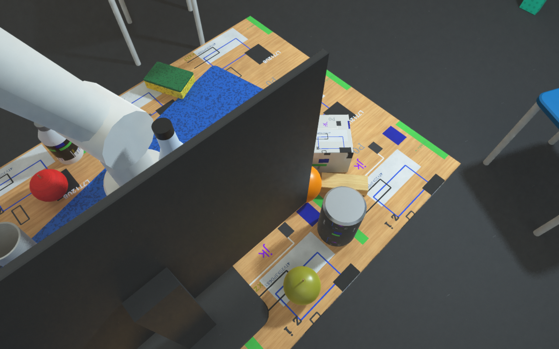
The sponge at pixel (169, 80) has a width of 7.1cm.
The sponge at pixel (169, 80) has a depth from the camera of 87.4cm.
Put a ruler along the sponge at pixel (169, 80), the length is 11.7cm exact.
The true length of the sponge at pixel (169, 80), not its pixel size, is 11.7cm.
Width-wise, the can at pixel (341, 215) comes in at 7.5cm.
